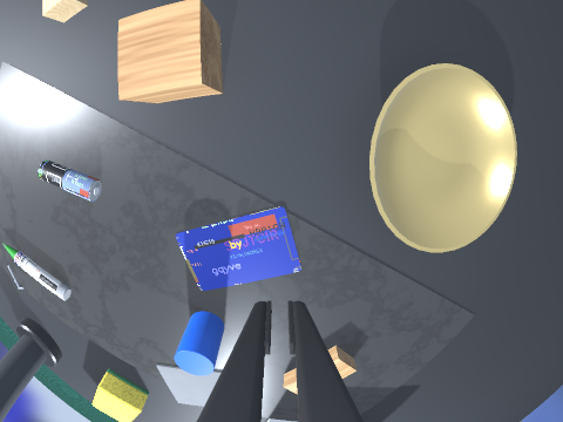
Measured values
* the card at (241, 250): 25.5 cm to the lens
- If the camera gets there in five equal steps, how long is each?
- 5.1 cm
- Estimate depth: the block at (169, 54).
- 14.1 cm
